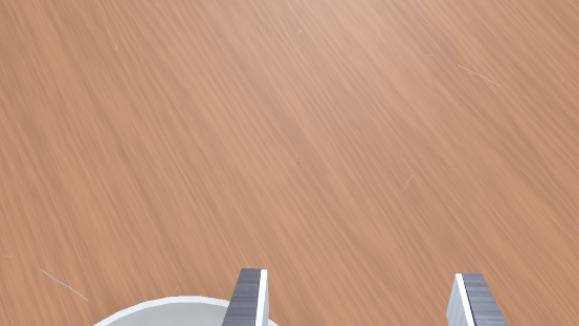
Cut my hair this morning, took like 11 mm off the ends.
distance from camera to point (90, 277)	323 mm
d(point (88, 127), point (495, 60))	279 mm
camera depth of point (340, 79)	393 mm
